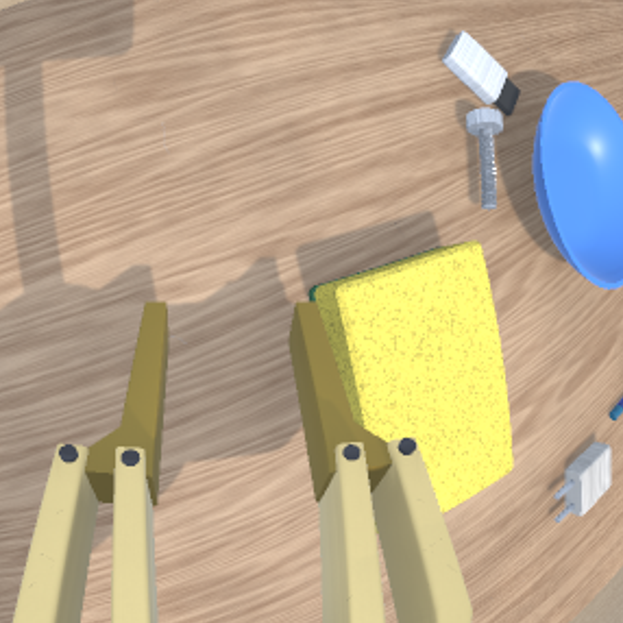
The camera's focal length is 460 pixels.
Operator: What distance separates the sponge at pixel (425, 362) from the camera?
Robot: 17 centimeters
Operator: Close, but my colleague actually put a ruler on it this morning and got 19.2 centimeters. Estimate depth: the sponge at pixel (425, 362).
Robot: 19.2 centimeters
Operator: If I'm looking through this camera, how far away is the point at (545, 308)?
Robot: 26.6 centimeters
